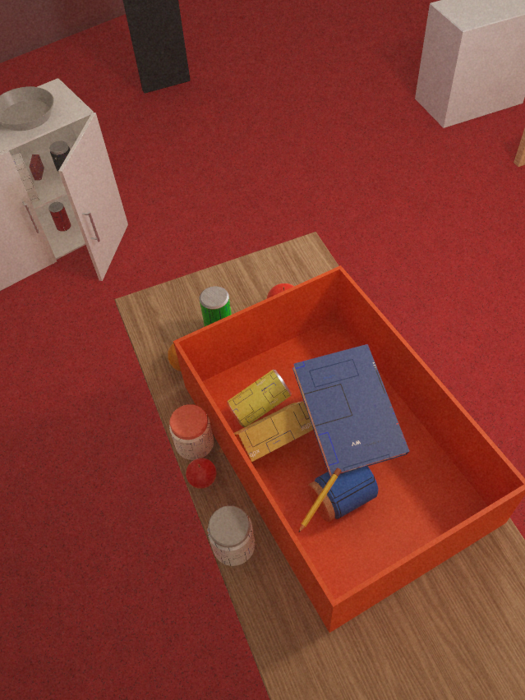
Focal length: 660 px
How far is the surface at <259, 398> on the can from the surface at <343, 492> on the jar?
25.4 cm
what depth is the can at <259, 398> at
132.5 cm
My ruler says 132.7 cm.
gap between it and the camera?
132.7 cm
